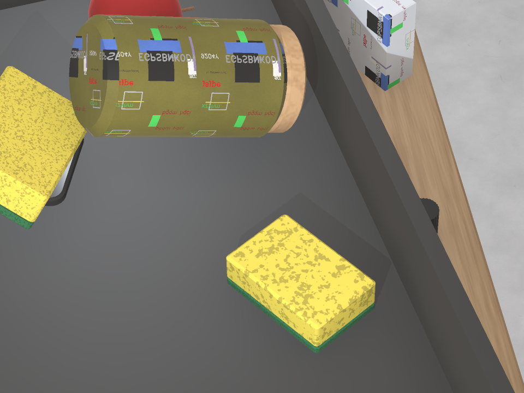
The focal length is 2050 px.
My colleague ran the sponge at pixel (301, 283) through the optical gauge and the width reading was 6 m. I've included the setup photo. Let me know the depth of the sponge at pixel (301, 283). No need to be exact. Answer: 133 centimetres
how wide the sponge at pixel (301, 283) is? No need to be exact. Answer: About 6 centimetres, going by the photo. Is 6 m a typo?
